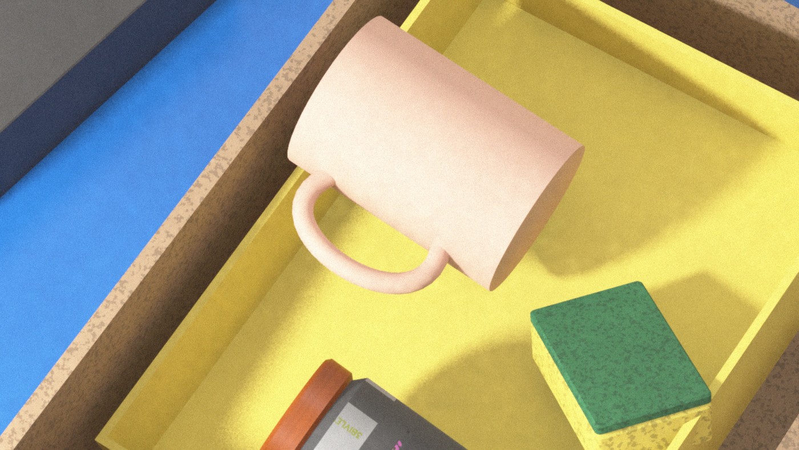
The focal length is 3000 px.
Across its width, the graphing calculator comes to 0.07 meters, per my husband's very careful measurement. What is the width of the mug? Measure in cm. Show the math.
Depth ≈ 138.7 cm
Edge pixels: (304, 109), (526, 252)
Size in the image = √((526 - 304)² + (252 - 109)²) = 264 px
True size = depth · size in the image / focal length = 138.7 · 264 / 3000 = 12.2 cm
